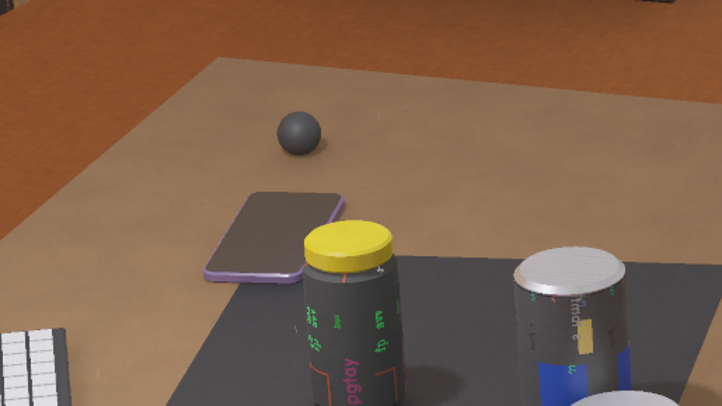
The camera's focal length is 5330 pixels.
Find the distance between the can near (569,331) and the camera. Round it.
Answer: 3.5 m
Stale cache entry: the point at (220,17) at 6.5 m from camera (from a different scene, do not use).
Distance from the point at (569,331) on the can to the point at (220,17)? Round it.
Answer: 3.4 m
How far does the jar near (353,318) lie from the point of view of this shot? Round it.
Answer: 3.6 m
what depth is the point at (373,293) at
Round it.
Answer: 3.6 m
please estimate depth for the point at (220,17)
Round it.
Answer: 6.9 m
